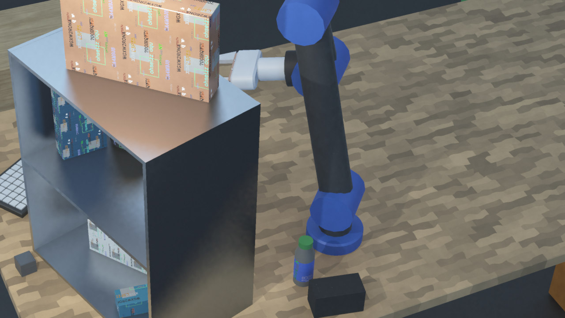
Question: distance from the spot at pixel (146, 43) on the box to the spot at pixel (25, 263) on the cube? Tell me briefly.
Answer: Looks like 0.65 m.

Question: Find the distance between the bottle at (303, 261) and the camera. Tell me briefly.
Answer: I'd say 2.49 m.

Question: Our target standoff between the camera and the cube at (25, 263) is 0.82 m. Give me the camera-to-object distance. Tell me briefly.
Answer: Roughly 2.5 m.

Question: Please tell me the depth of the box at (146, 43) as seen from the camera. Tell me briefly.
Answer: That's 2.11 m.

